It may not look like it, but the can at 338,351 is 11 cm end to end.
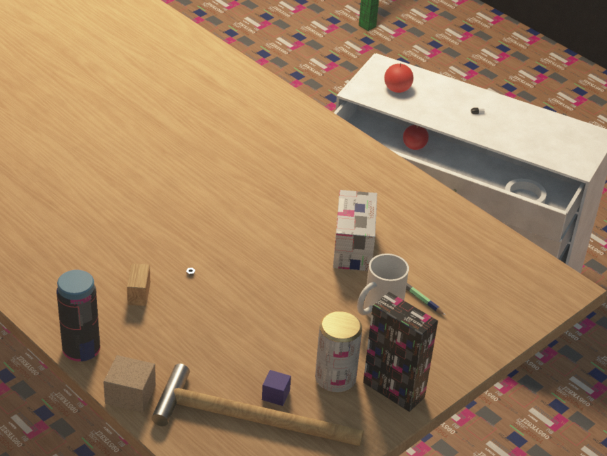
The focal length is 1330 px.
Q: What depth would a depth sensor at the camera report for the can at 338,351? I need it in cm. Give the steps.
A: Actual size ~ 11.0 cm (your figure)
Opposite edges: (334, 392), (342, 311)
Apparent size = sqrt((342 - 334)**2 + (392 - 311)**2) = 81 px
Depth = focal length * actual size / apparent size = 1330 * 11.0 / 81 = 180.6 cm
